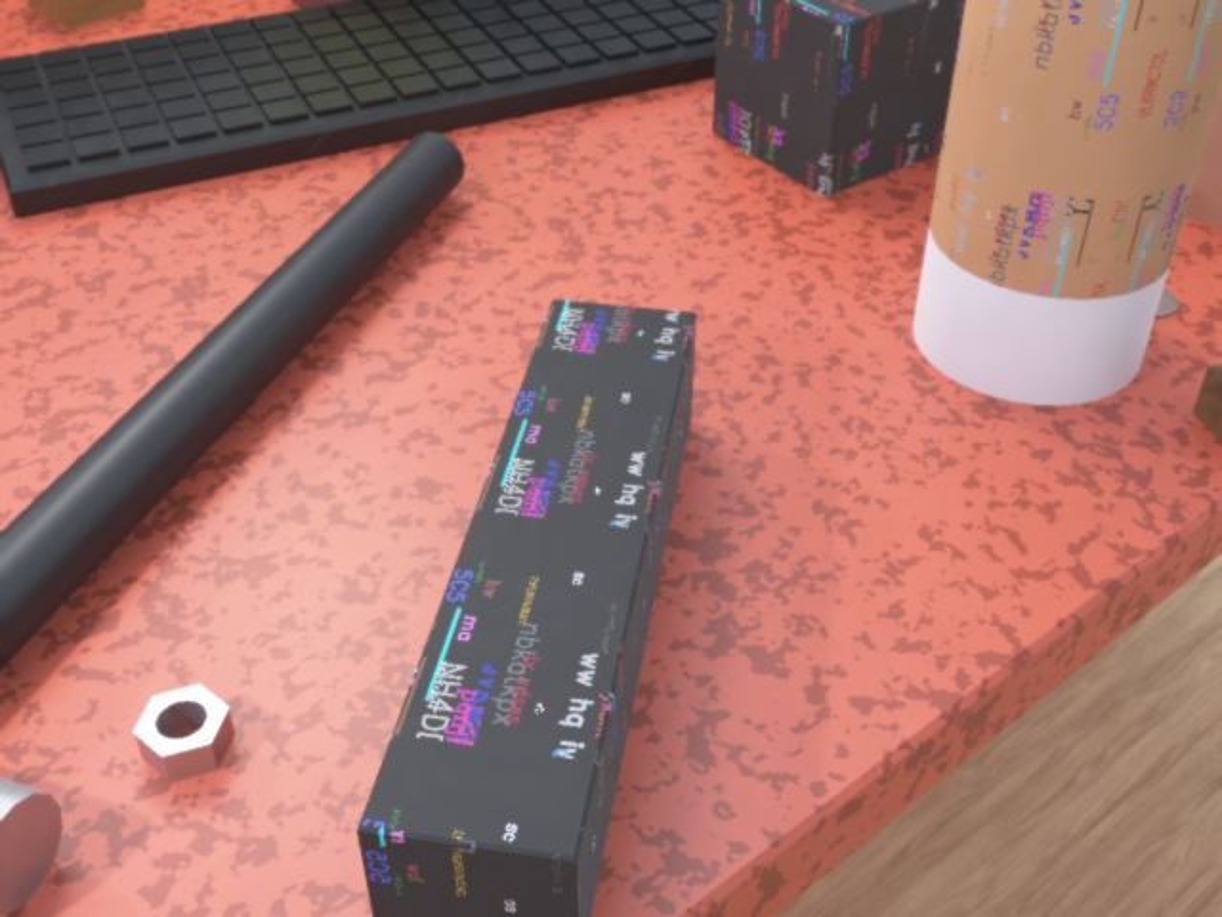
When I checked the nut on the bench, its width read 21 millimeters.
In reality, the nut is 21 millimeters wide.
